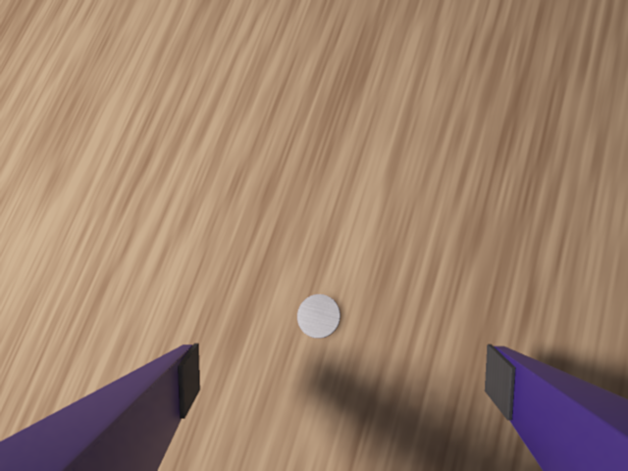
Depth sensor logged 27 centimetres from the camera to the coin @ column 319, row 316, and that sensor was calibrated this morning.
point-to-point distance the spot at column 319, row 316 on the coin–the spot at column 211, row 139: 15.5 centimetres.
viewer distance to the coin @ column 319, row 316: 27 centimetres.
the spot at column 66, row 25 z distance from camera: 40.8 centimetres.
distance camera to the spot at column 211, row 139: 33.1 centimetres.
